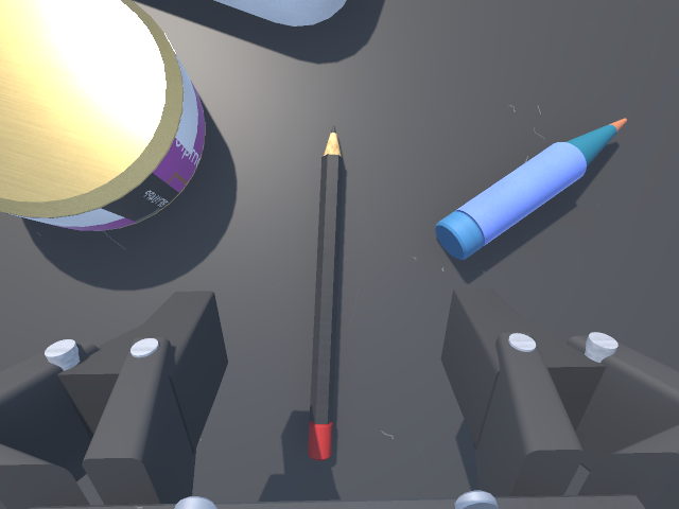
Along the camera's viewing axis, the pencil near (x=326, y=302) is 14 centimetres out.
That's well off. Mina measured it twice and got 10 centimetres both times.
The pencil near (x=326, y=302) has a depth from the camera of 10 centimetres.
